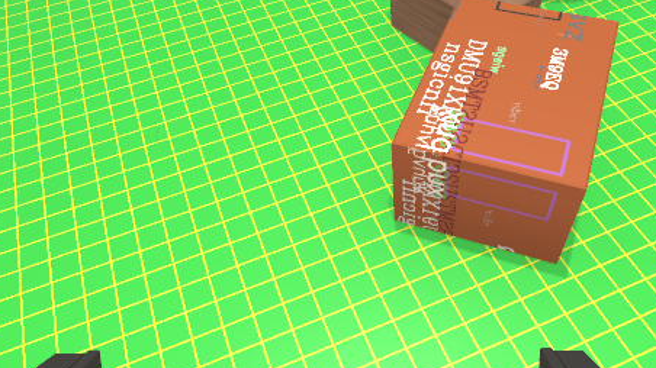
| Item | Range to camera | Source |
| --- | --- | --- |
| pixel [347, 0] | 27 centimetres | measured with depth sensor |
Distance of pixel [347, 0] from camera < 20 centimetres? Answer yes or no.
No.

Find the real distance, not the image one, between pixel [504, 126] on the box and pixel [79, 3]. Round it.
About 22 centimetres.

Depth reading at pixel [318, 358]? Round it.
About 16 centimetres.

